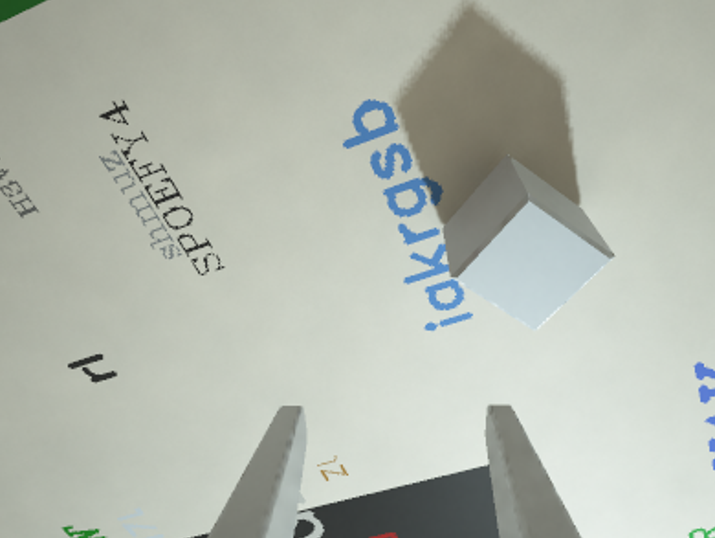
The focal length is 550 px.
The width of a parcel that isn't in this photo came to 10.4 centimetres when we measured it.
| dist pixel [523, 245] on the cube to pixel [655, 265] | 7.2 centimetres |
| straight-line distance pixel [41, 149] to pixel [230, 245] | 7 centimetres |
